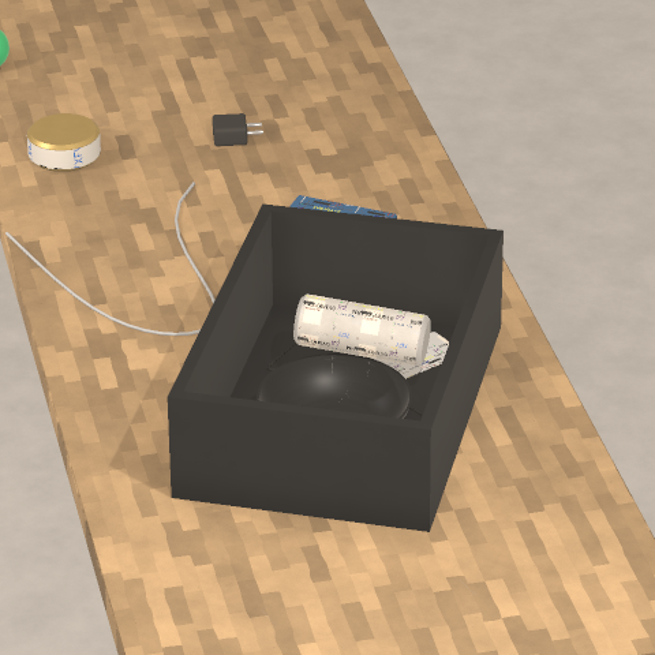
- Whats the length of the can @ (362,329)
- Around 0.14 metres.
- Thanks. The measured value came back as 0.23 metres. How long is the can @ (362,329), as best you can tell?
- 0.23 metres.
